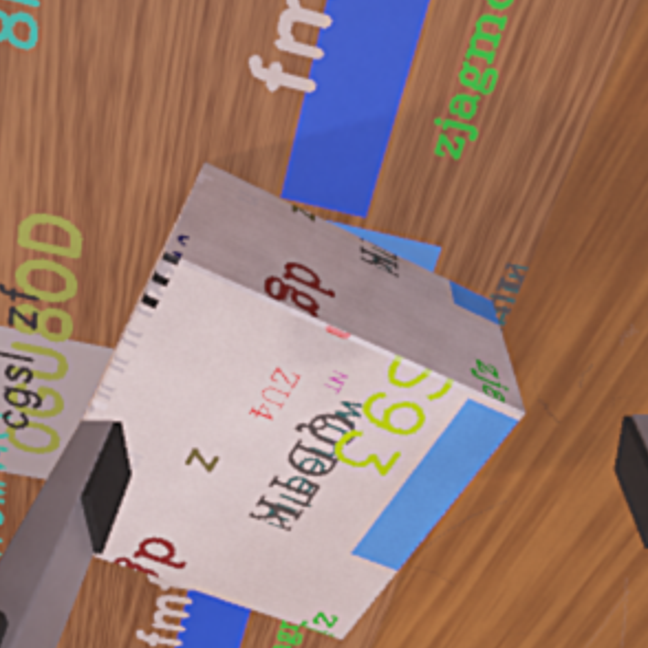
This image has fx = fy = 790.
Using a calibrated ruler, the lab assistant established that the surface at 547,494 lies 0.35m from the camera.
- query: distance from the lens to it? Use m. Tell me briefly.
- The answer is 0.35m.
